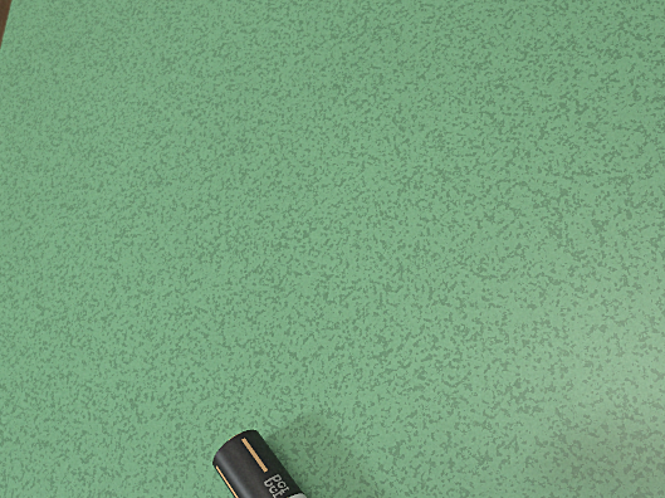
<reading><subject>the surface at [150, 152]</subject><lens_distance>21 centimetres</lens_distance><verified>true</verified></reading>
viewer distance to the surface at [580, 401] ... 13 centimetres
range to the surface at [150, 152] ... 21 centimetres
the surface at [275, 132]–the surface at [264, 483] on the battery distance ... 10 centimetres
